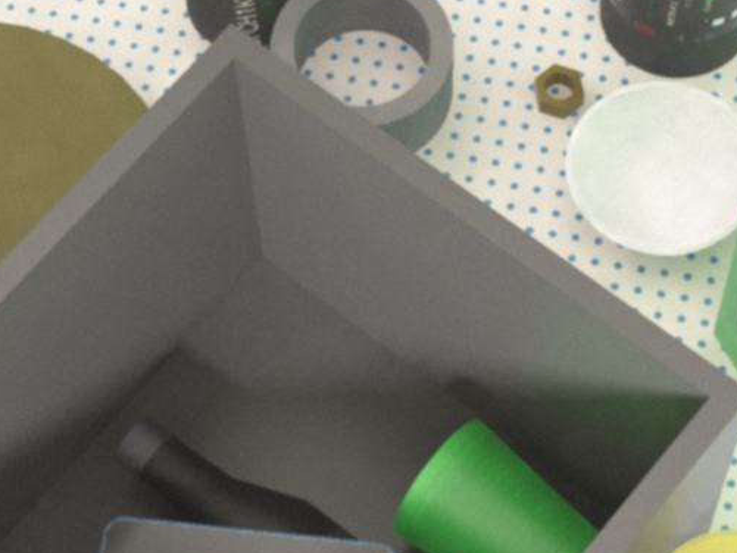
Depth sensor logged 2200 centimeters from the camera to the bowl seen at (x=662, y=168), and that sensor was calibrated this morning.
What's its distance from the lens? About 135.3 centimeters, going by the photo. Is 2200 centimeters a typo?
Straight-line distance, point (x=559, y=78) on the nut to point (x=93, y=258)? The distance is about 34.5 centimeters.
